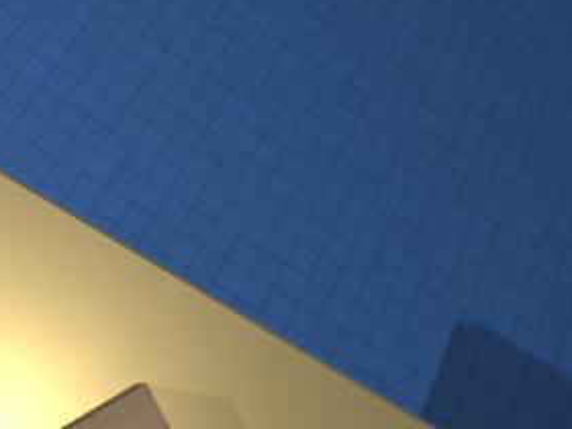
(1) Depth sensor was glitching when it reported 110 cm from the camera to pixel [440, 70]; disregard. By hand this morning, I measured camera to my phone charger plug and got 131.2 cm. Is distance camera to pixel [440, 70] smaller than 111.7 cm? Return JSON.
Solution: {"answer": false}
